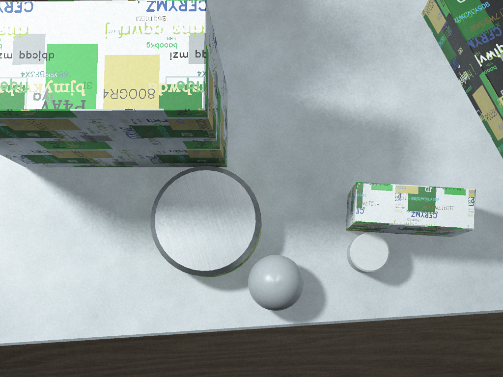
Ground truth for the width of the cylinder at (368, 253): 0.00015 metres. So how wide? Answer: Roughly 0.032 metres. The 0.00015 metres figure must have the wrong number or unit.
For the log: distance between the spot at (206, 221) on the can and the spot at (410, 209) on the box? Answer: approx. 0.153 metres
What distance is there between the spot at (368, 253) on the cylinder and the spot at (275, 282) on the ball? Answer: approx. 0.075 metres
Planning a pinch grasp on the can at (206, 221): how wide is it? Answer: approx. 0.085 metres
